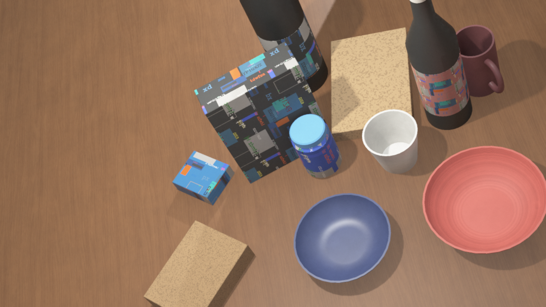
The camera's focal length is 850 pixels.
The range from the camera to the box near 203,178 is 4.8 feet.
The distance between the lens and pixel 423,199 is 4.2 feet.
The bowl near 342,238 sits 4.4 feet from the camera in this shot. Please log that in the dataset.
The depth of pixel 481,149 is 4.3 feet.
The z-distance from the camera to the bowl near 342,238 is 4.4 feet.
